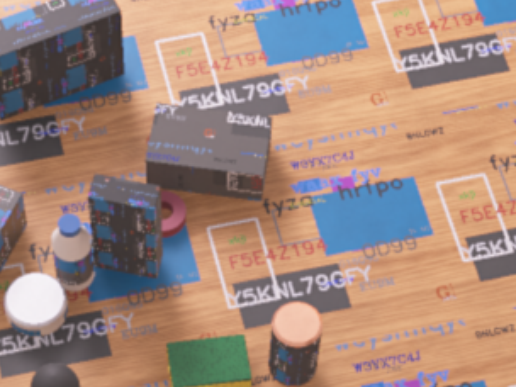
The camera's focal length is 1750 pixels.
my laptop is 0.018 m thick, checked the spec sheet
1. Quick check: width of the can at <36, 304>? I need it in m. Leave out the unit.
0.08
